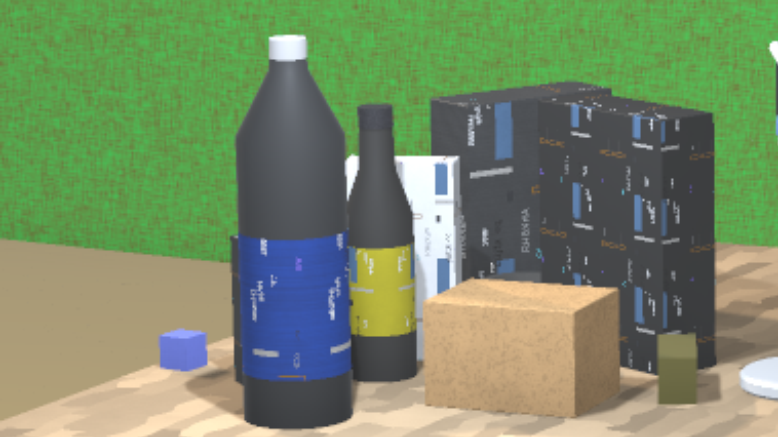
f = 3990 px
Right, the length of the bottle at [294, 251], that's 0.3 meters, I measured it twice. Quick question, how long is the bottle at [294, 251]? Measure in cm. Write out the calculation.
True size ≈ 30.0 cm (from the question)
There's nothing to calculate: the length is 30.0 cm.
